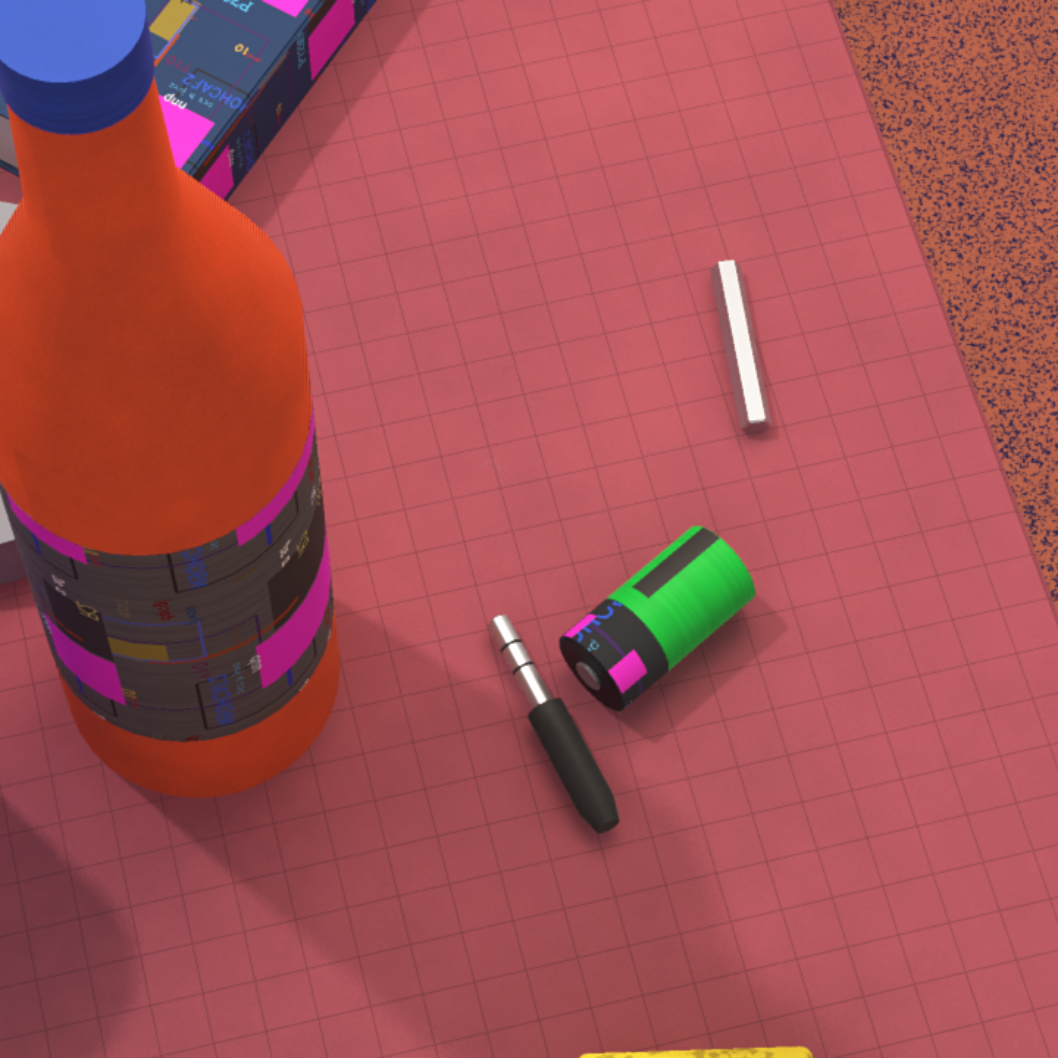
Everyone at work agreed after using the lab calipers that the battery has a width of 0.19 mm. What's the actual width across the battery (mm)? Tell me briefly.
Roughly 25 mm. The 0.19 mm figure must have the wrong number or unit.

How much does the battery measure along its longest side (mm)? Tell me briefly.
55 mm, roughly.

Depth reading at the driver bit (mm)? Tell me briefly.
Around 854 mm.

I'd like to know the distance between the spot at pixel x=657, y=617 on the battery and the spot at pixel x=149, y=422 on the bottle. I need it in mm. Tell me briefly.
It's about 213 mm.

